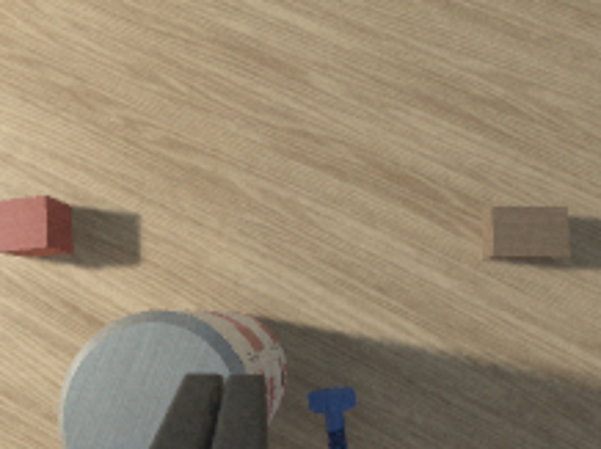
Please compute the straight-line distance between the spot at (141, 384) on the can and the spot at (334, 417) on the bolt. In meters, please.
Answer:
0.125 m
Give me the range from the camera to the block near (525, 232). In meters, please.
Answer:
0.272 m
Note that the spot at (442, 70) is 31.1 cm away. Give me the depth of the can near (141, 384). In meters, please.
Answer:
0.173 m
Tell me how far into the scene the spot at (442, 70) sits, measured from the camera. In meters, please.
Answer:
0.311 m
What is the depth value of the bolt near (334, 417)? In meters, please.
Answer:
0.268 m
